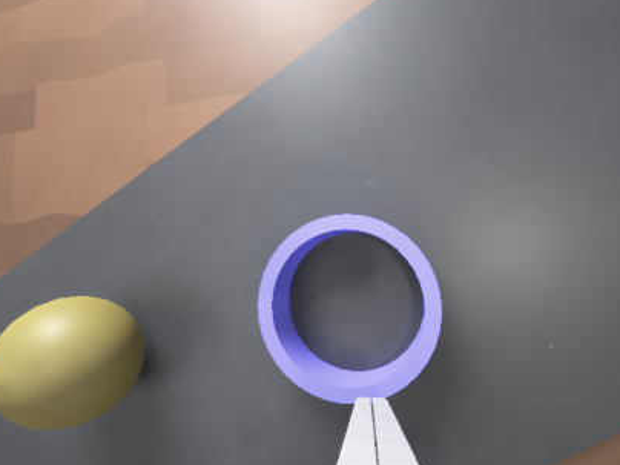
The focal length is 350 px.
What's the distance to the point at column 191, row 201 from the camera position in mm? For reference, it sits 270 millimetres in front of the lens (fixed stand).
270
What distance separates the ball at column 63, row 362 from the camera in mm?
208
